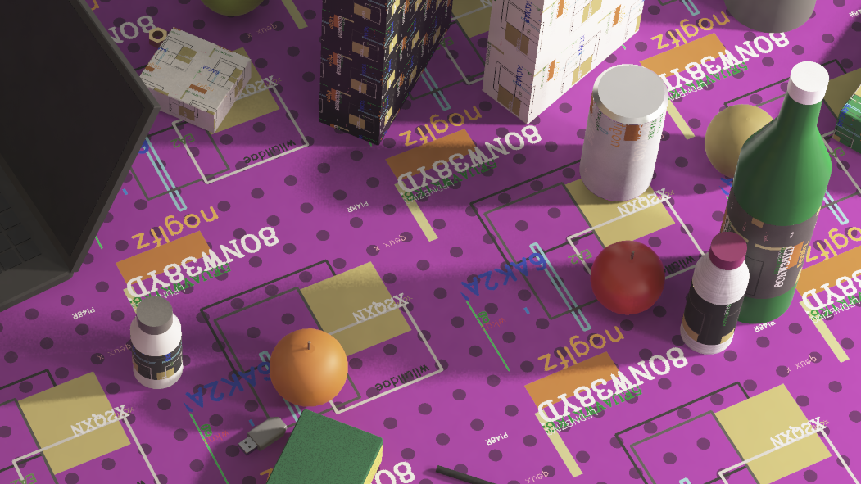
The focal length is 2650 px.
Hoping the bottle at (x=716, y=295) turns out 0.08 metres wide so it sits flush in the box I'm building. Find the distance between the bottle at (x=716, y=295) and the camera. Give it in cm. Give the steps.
Physical size ≈ 4.5 cm
Opposite edges: (691, 286), (743, 299)
Apparent size = √((743 − 691)² + (299 − 286)²) = 54 px
Distance = focal length × physical size / apparent size = 2650 × 4.5 / 54 = 220.8 cm
